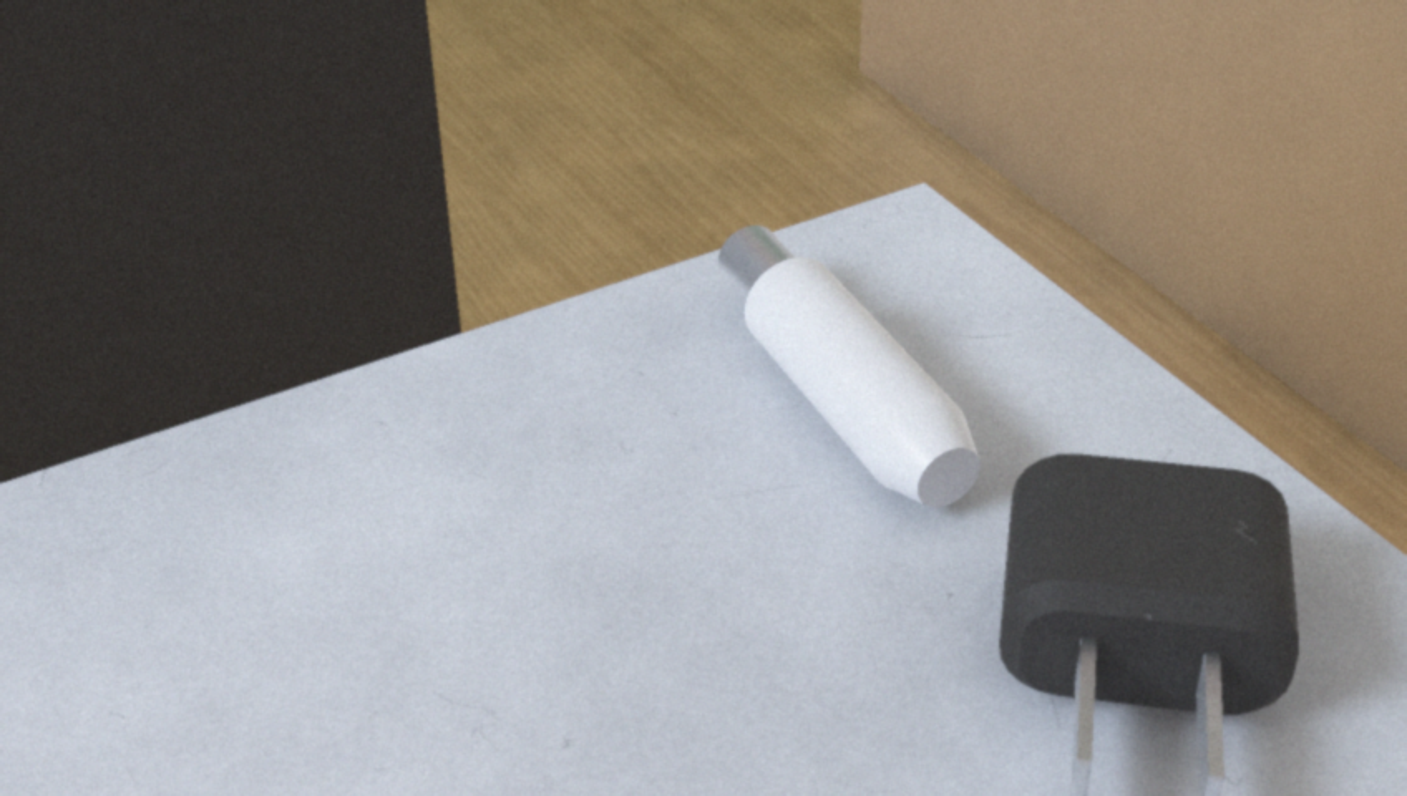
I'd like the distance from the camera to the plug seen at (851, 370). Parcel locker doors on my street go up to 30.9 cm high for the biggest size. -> Roughly 24.6 cm.
